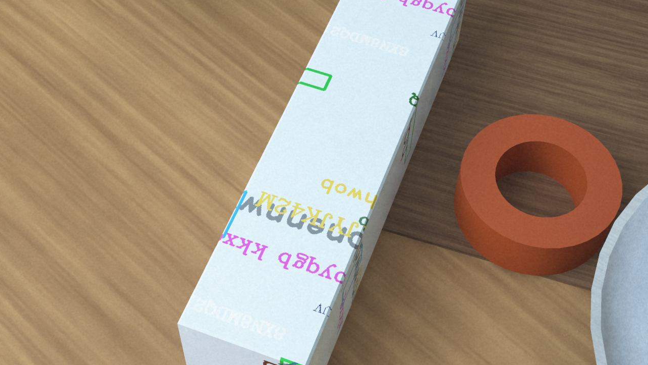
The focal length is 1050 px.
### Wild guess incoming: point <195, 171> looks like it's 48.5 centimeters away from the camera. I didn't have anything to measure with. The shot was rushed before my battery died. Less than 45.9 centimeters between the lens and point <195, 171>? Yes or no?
Yes.

